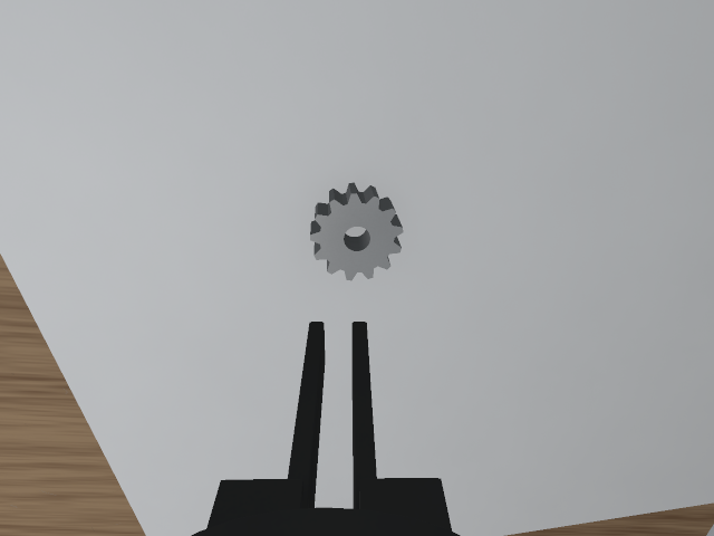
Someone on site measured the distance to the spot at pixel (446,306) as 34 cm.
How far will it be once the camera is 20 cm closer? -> 14 cm
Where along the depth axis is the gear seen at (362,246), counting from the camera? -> 29.5 cm
